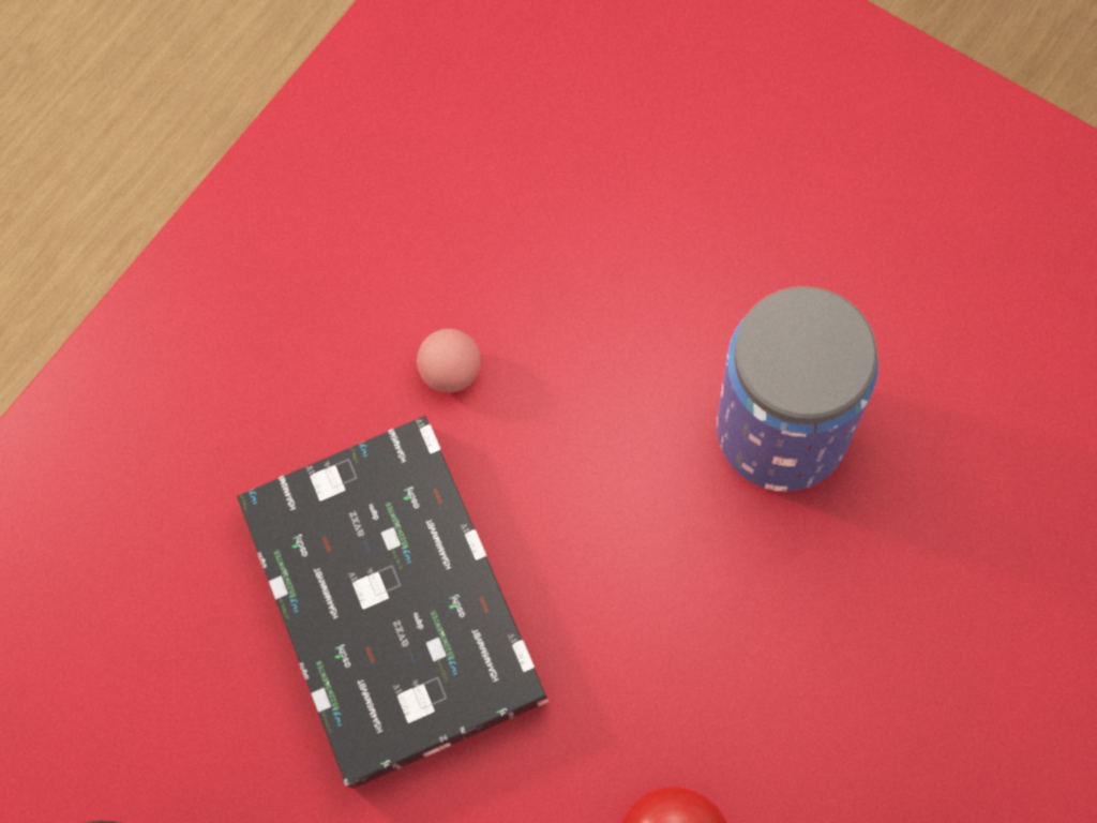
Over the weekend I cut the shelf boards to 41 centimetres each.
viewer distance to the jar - 86 centimetres.
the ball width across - 4 centimetres.
